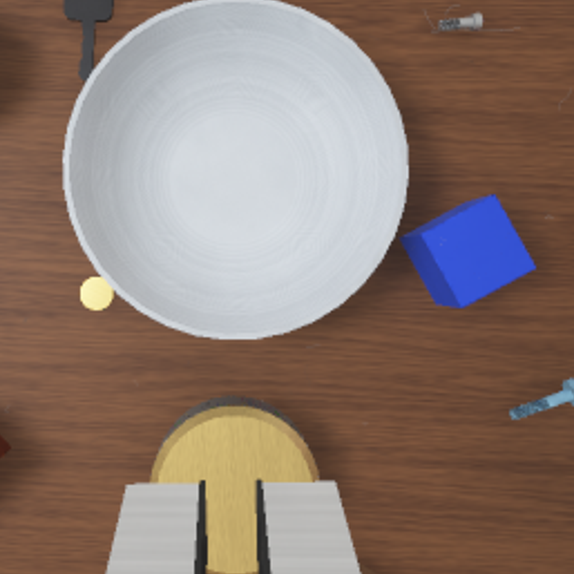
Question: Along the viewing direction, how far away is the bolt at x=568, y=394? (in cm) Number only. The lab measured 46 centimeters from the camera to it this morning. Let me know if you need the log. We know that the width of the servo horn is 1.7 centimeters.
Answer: 46

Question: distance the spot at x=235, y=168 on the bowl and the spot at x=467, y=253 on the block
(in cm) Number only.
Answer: 16

